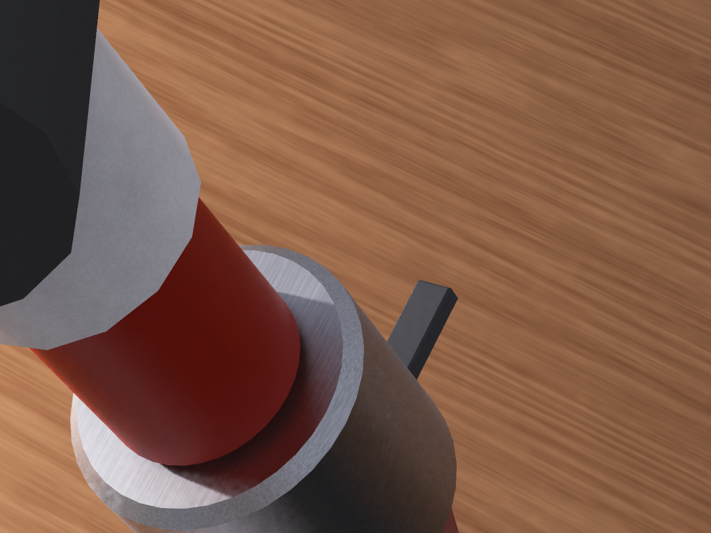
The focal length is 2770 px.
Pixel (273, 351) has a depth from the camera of 583 mm.
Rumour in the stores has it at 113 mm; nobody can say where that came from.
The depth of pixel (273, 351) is 583 mm.
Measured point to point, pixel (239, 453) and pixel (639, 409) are 387 mm apart.
